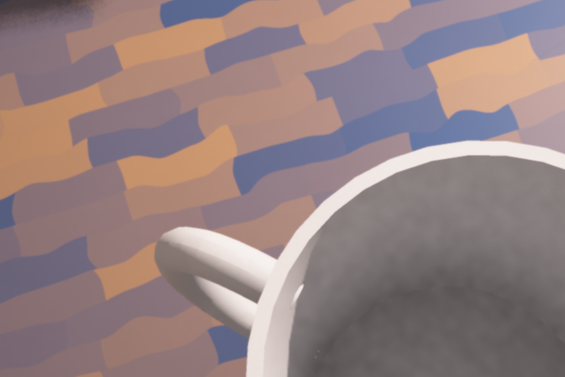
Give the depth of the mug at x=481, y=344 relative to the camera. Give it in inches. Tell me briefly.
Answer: Roughly 10.4 inches from the viewpoint.
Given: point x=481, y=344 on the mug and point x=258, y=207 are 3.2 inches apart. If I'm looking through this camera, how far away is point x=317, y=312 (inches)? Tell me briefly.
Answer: Depth: 8.7 inches.
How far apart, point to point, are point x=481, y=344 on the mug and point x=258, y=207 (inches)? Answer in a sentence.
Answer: I get 3.2 inches.
